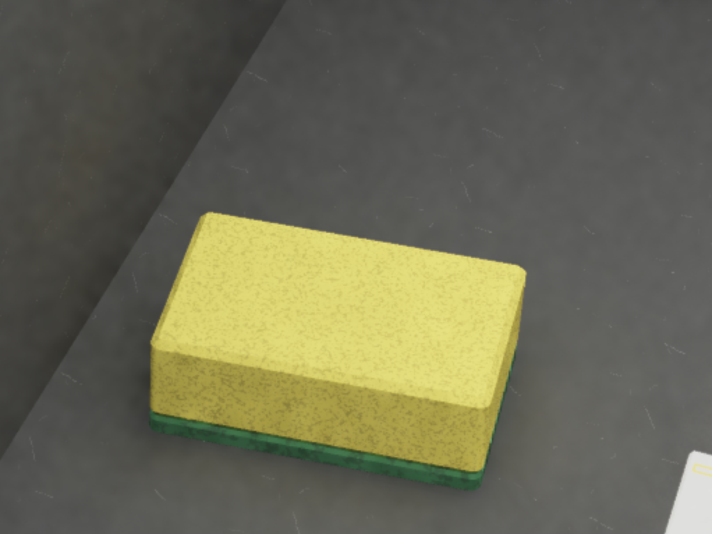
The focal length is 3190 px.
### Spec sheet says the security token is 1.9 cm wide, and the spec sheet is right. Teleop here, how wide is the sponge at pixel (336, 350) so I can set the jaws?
About 6.5 cm

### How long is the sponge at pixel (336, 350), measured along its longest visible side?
About 9.3 cm

